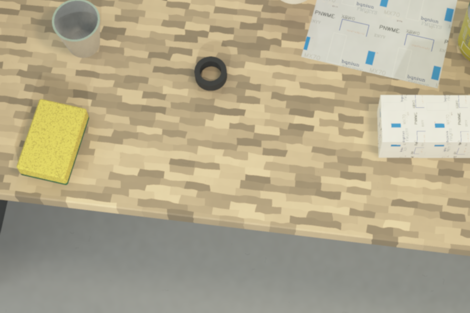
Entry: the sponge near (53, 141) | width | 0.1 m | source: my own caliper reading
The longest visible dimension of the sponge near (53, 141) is 0.15 m.
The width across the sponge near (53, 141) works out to 0.1 m.
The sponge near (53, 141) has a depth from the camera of 2.23 m.
